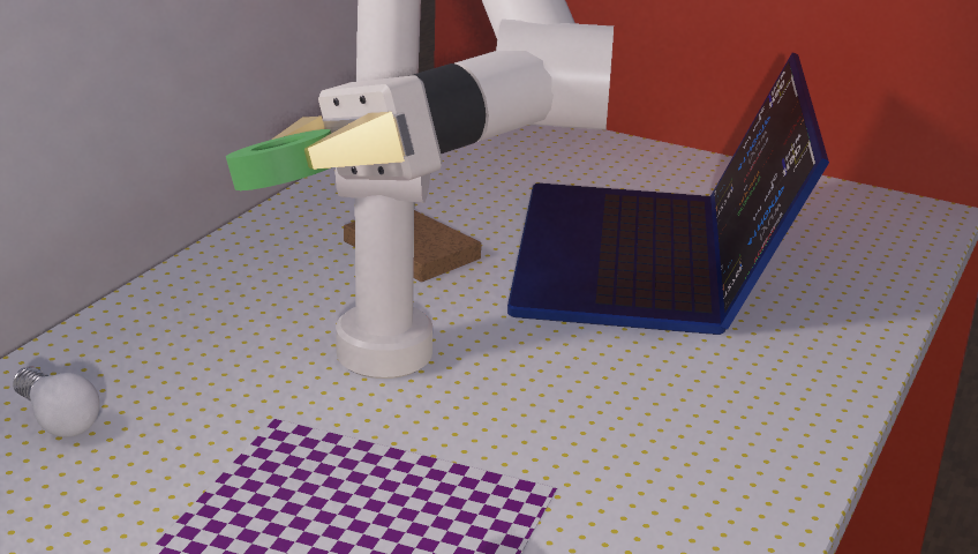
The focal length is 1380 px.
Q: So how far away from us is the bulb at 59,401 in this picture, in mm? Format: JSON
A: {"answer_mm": 1087}
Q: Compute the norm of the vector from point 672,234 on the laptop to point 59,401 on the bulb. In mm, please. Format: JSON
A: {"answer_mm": 674}
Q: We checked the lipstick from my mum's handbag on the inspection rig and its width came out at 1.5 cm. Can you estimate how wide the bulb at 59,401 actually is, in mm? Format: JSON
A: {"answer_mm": 46}
